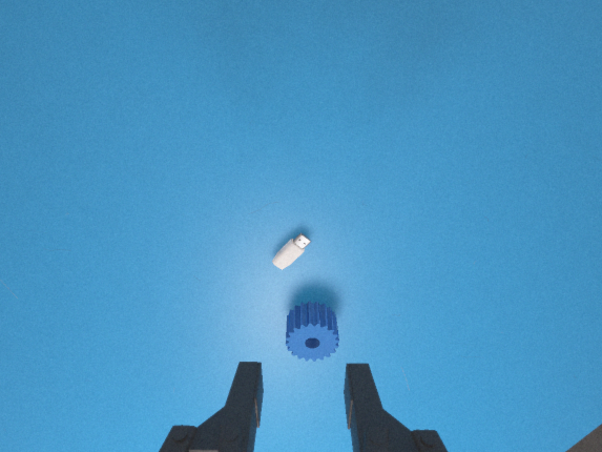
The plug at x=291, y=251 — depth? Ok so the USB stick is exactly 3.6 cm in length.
~19.9 cm.
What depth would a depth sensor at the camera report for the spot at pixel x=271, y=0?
~14.4 cm.
